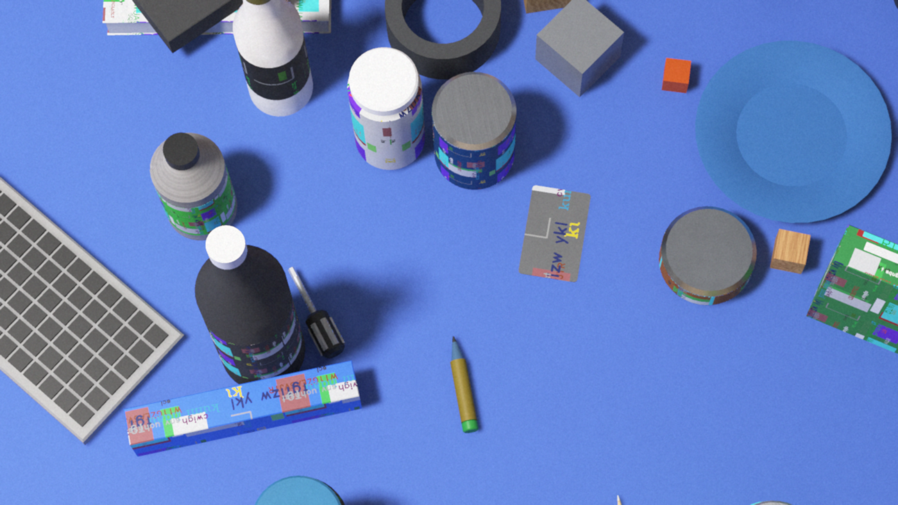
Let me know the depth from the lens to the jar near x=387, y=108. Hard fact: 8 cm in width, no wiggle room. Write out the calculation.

True size = 8.0 cm (as stated)
Edges: (351, 111), (422, 106)
Size in the image = √((422 − 351)² + (111 − 106)²) = 71 px
Focal length ≈ 2180 px
Depth = focal length × true size / size in the image = 2180 × 8.0 / 71 = 245.6 cm
